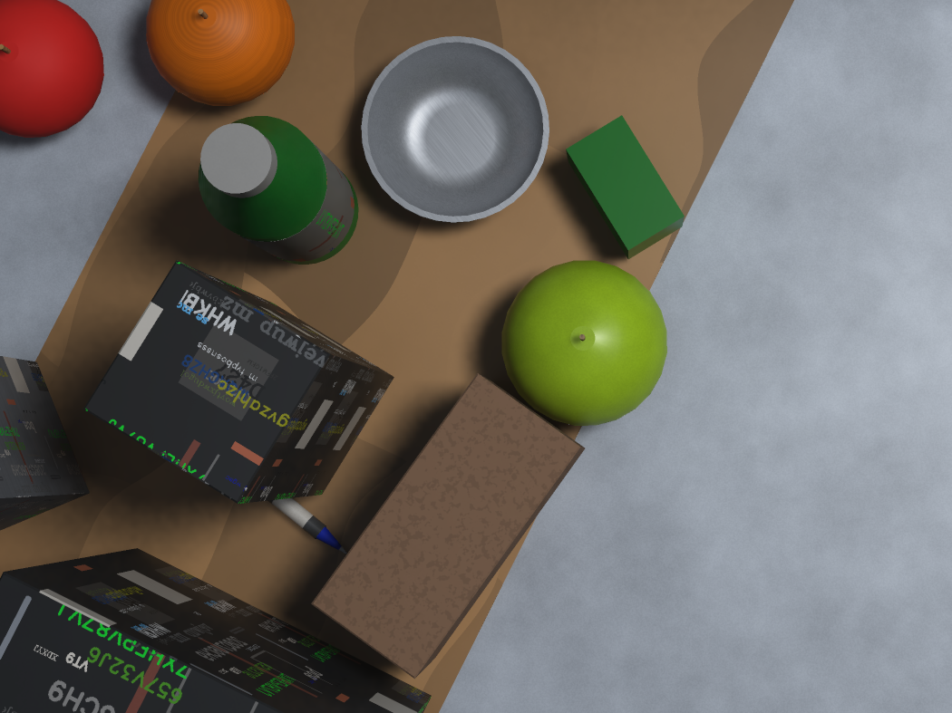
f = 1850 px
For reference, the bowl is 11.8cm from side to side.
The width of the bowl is 11.8cm.
